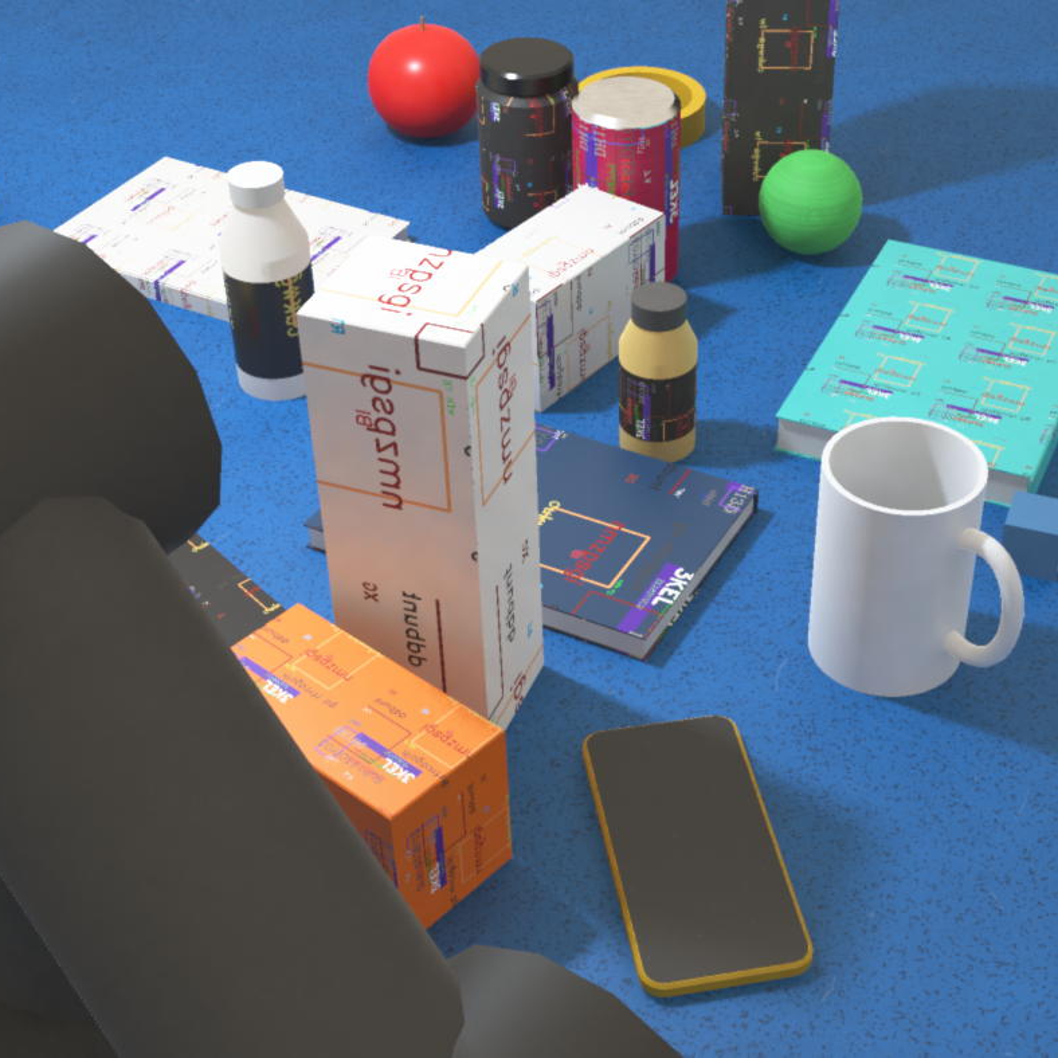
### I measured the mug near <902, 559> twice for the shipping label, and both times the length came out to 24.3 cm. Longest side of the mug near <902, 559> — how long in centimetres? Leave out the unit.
24.3

